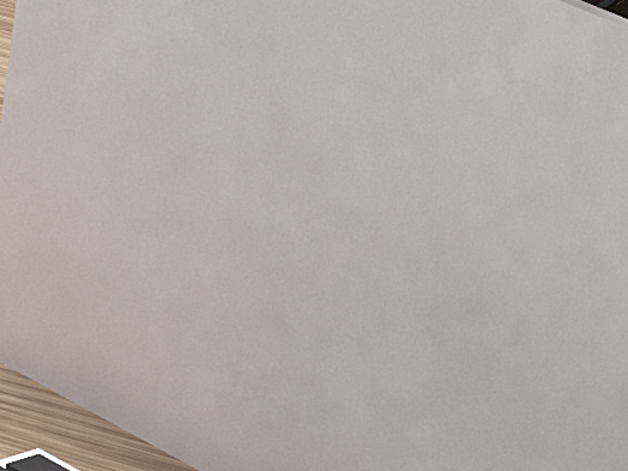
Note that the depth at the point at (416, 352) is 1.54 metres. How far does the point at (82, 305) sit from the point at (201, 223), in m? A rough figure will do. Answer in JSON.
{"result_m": 0.09}
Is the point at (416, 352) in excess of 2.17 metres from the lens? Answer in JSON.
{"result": false}
